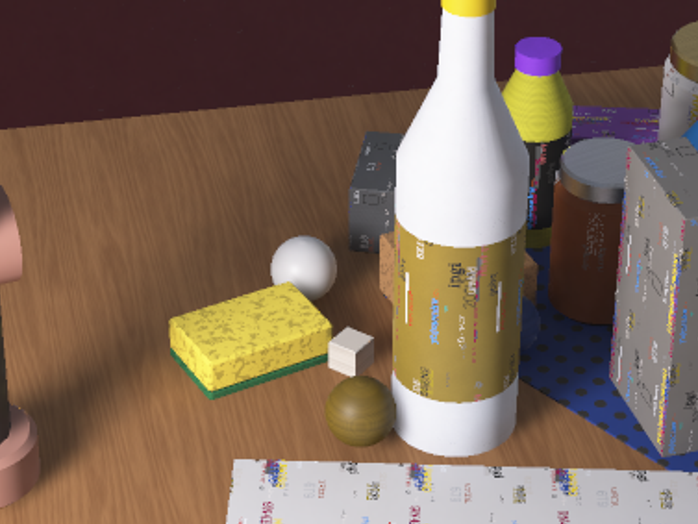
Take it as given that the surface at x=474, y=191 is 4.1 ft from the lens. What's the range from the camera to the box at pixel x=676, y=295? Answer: 4.2 ft.
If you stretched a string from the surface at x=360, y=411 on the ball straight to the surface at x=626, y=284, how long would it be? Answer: 0.5 ft.
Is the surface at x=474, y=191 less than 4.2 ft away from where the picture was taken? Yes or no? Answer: Yes.
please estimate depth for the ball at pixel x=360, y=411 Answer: 4.4 ft.
